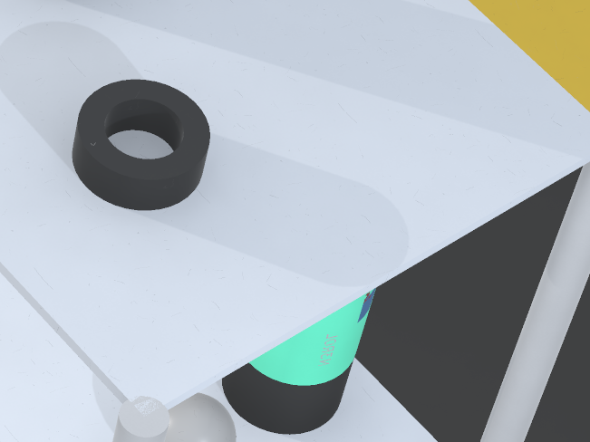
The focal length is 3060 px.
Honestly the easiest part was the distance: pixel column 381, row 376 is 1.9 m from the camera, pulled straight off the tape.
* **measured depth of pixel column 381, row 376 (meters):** 1.9
